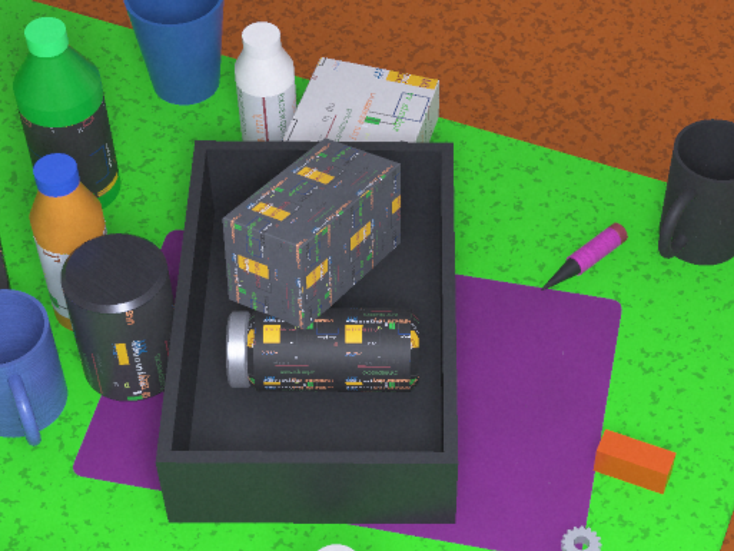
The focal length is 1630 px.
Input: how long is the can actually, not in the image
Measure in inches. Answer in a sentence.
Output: The overall length of the can works out to 4.9 inches.
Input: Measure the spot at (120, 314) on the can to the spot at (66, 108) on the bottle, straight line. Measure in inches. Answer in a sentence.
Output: Measured in 3D, the distance from the spot at (120, 314) on the can to the spot at (66, 108) on the bottle is 7.8 inches.
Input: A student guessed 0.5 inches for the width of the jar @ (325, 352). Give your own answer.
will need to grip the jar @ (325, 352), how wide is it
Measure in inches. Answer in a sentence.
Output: The width across the jar @ (325, 352) works out to 2.2 inches.
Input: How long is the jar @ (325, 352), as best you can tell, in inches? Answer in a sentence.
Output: The span of the jar @ (325, 352) along its longest direction is 5.4 inches.
